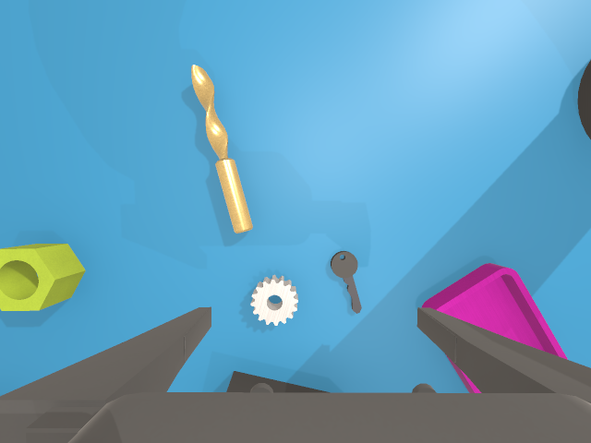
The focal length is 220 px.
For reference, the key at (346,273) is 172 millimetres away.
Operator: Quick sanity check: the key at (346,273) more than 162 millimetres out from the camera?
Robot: yes
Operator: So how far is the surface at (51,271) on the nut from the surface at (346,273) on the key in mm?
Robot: 207
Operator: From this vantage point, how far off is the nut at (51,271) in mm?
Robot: 150
